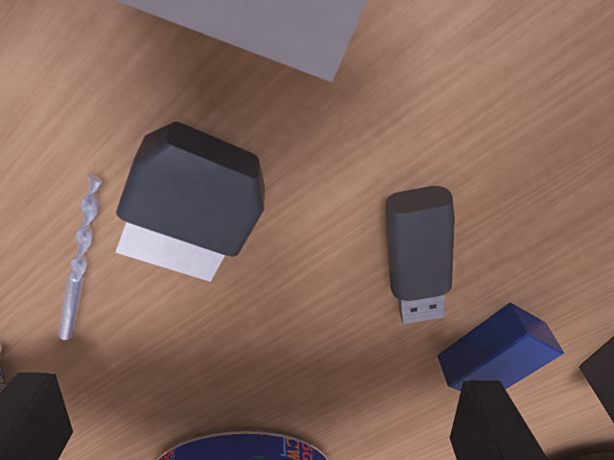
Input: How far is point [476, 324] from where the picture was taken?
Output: about 0.141 meters
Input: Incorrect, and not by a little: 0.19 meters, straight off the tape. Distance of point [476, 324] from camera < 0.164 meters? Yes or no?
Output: no
